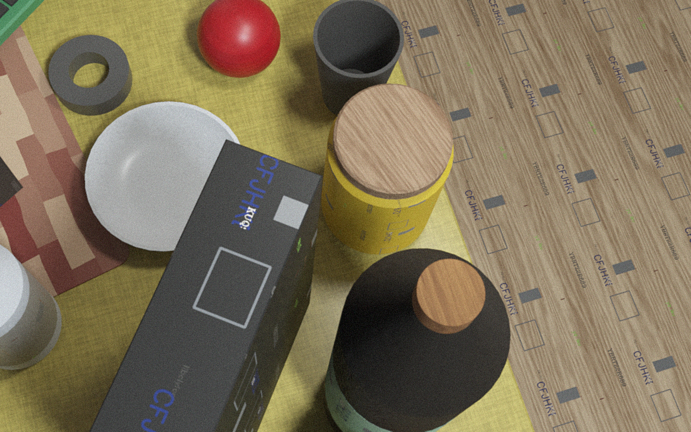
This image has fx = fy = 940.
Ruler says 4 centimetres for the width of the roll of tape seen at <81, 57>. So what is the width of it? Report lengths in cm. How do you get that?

Physical span = 4.0 cm (as stated)
There's nothing to calculate: the width is 4.0 cm.
